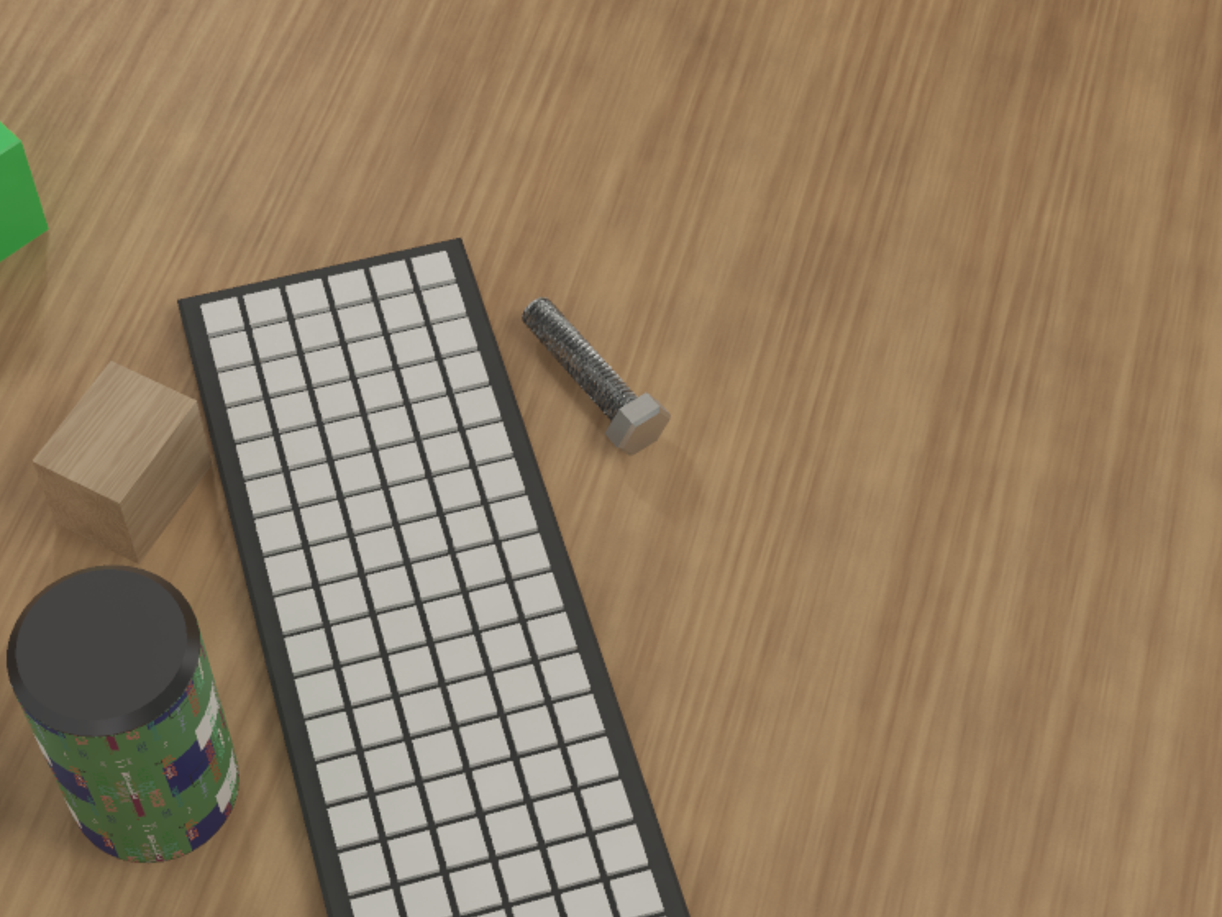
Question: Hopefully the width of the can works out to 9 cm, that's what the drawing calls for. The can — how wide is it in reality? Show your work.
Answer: Distance: about 72.5 cm
Endpoints: (43, 754), (212, 673)
Size in pixels = sqrt((212 - 43)^2 + (754 - 673)^2) = 187 px
Focal length: about 2090 px
True size = distance * size in pixels / focal length = 72.5 * 187 / 2090 = 6.5 cm
